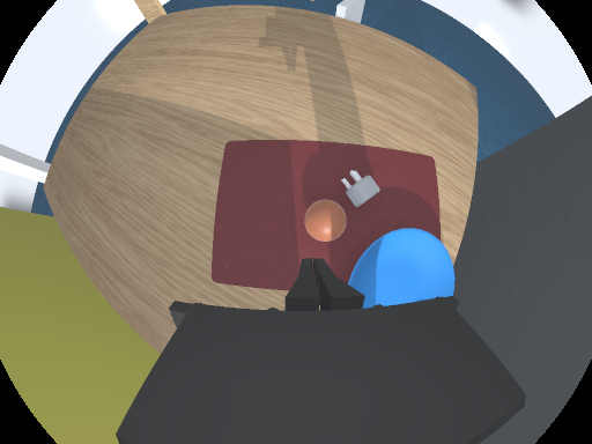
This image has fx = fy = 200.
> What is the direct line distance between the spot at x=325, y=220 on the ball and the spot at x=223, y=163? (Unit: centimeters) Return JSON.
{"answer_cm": 19.8}
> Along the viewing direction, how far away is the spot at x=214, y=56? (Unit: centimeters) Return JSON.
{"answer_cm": 35.5}
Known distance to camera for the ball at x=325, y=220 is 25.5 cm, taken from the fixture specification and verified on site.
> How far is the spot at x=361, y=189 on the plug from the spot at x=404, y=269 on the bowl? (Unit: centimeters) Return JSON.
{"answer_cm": 15.3}
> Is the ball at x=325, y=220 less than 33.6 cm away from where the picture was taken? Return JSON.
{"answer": true}
